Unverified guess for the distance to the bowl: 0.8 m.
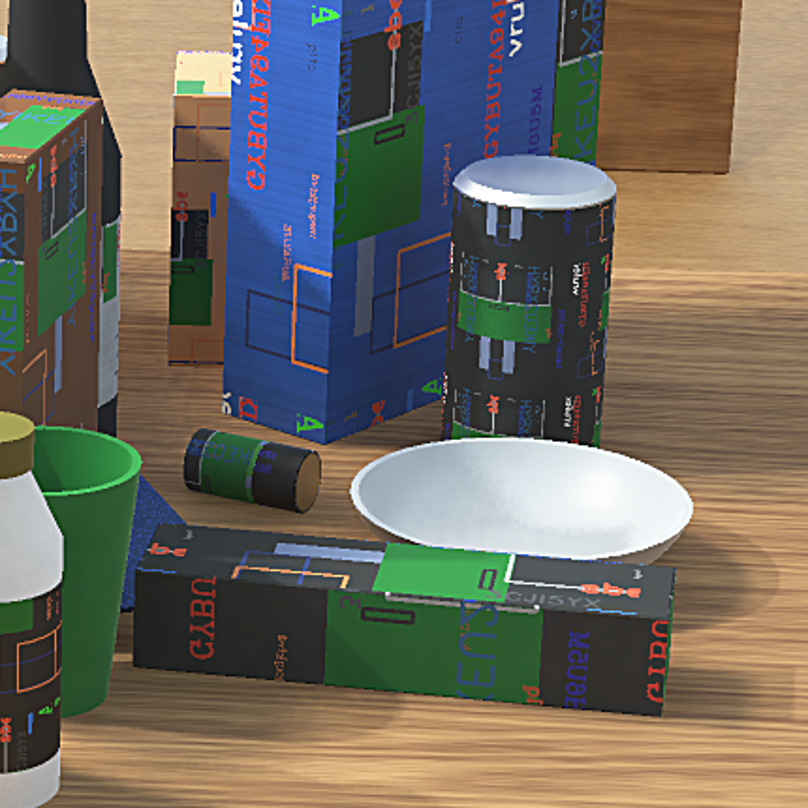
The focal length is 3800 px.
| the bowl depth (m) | 1.52 |
